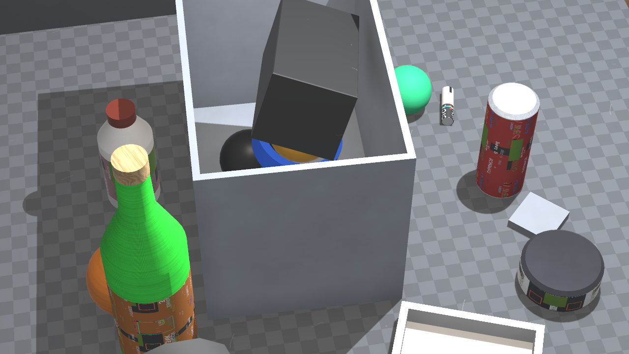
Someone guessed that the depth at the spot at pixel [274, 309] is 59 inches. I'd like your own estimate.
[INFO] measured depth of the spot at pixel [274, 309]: 50 inches
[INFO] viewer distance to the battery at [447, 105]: 57 inches
